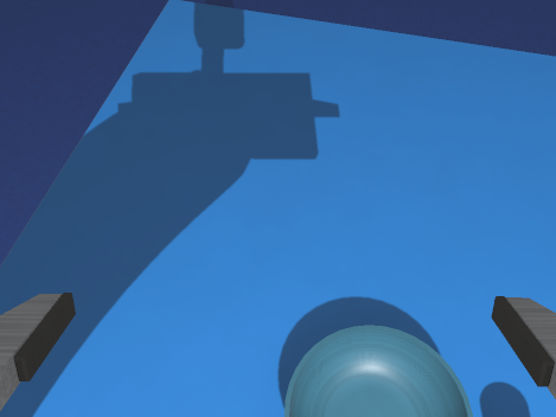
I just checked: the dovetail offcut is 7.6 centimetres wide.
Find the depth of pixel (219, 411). 32.4 centimetres.
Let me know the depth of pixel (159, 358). It's about 34.4 centimetres away.
